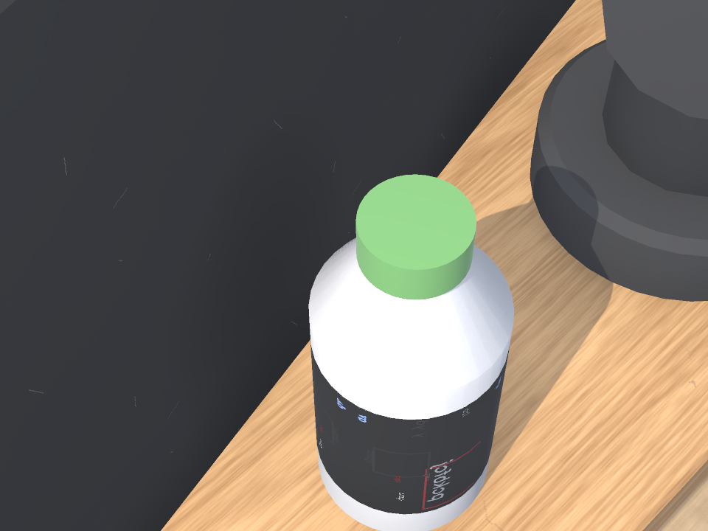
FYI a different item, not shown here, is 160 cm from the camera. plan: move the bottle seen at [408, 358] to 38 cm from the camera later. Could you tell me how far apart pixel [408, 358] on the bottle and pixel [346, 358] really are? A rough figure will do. 2 cm
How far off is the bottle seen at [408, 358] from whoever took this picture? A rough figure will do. 32 cm
